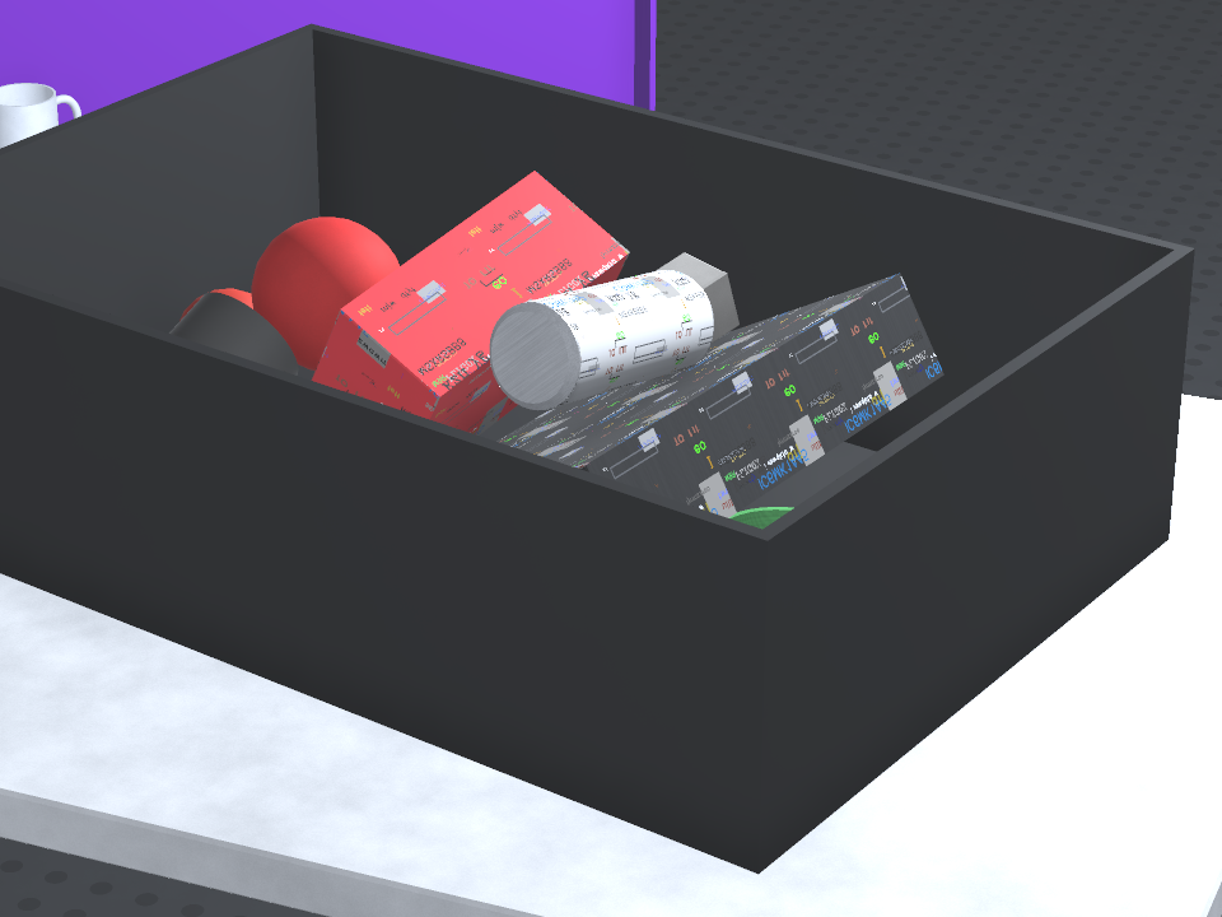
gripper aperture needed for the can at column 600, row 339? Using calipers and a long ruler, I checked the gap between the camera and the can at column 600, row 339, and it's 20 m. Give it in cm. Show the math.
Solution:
20 m can't be right, so I'll go by the picture.
Depth ≈ 160.4 cm
Endpoints: (587, 288), (616, 388)
Size in pixels = sqrt((616 - 587)^2 + (388 - 288)^2) = 104 px
Focal length ≈ 3260 px
Actual size = depth * size in pixels / focal length = 160.4 * 104 / 3260 = 5.1 cm
